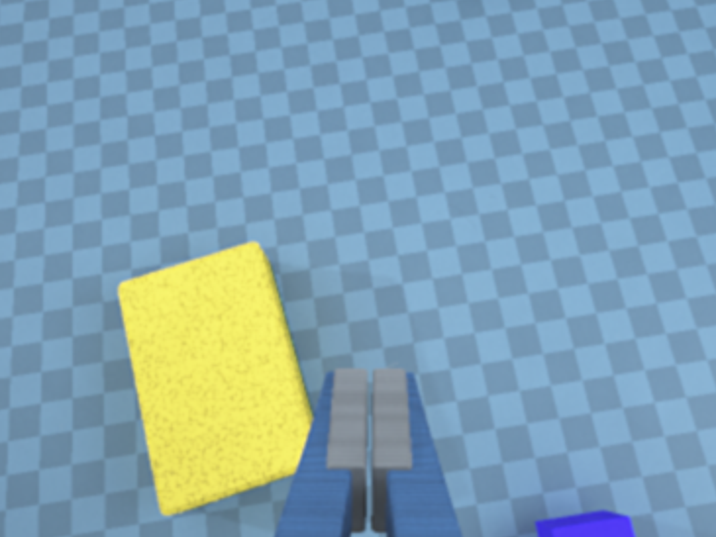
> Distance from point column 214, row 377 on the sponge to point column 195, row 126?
13.2 cm
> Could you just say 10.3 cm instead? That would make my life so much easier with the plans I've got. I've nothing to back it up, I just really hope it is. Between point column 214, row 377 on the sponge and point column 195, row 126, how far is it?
13.2 cm
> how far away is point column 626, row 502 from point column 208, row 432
16.5 cm
